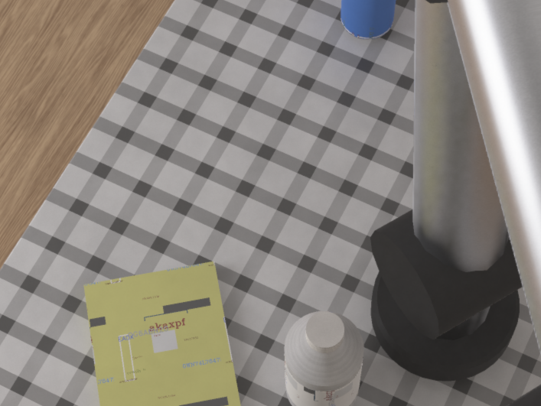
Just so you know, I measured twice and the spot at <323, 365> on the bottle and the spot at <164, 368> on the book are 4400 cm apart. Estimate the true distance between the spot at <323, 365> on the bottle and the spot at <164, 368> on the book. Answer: That 4400 cm doesn't fit this picture. I'd estimate 17.7 cm.
